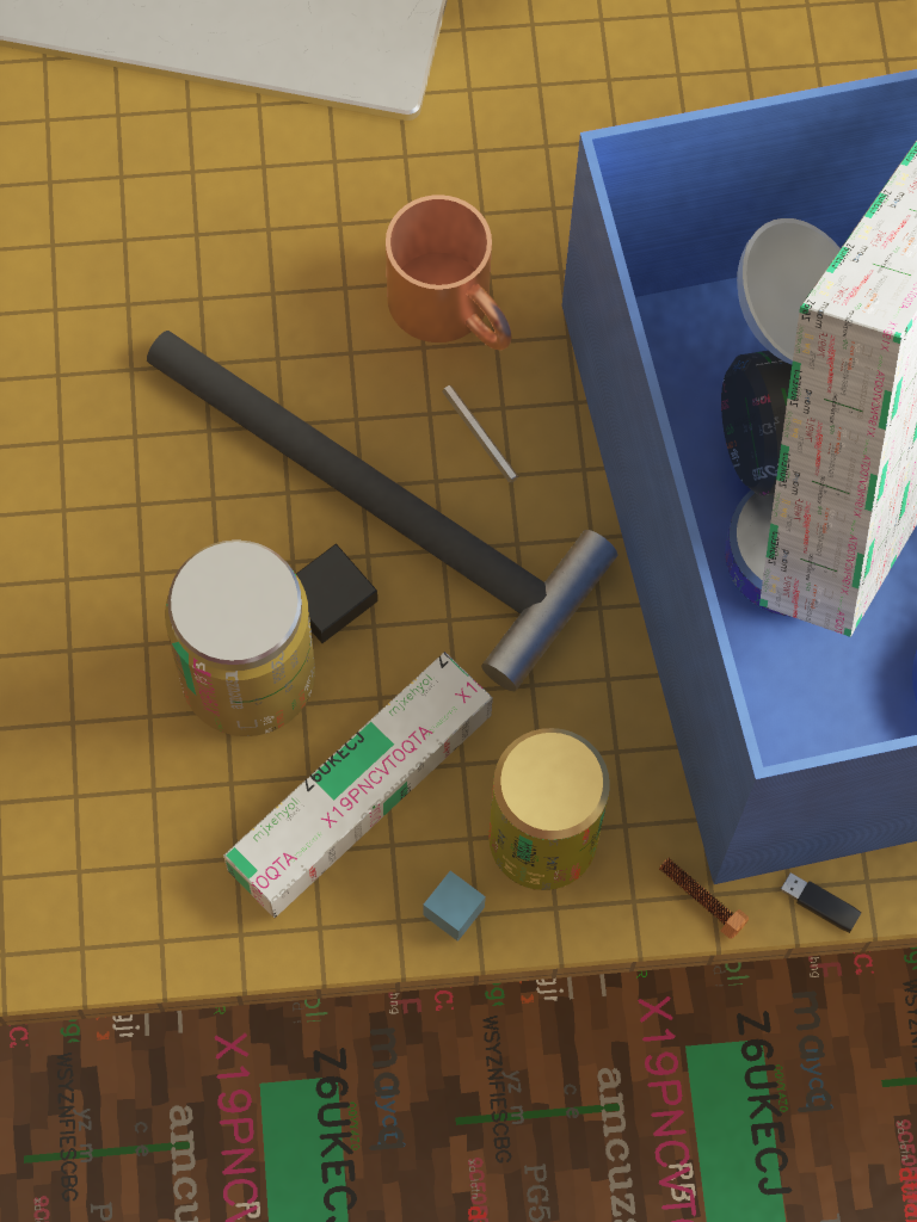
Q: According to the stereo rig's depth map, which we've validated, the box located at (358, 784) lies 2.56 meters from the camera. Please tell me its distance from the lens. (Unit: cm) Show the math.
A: Distance from the camera ≈ 256.0 cm (from the question)
Answer: 256.0 cm
